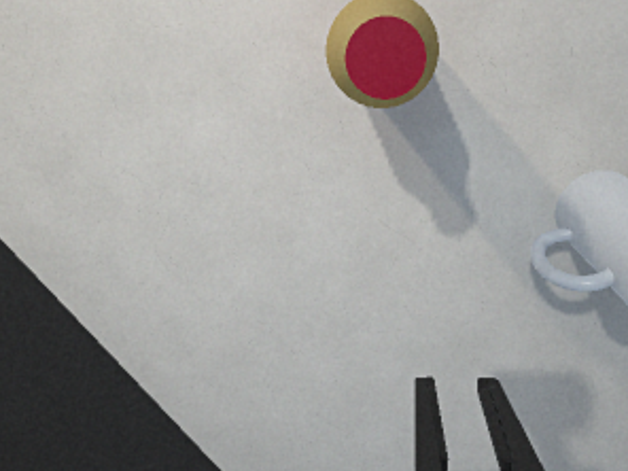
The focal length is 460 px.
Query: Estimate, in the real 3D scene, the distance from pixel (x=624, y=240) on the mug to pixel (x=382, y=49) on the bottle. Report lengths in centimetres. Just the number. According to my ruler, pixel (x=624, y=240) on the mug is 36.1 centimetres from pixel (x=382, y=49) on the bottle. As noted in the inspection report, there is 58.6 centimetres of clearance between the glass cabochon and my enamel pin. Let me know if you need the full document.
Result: 36.1
